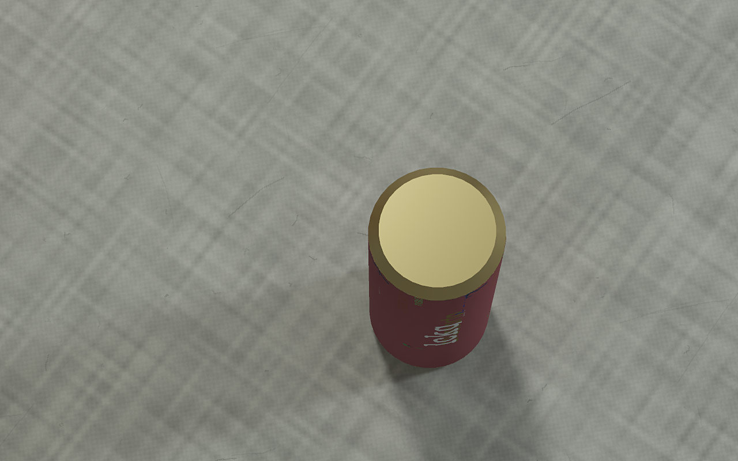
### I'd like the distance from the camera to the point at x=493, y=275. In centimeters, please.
76

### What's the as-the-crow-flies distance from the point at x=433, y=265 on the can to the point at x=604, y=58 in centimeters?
21

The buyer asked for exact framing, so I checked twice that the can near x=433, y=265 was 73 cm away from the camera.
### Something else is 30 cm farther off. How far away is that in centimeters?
103

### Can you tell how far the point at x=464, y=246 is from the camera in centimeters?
73

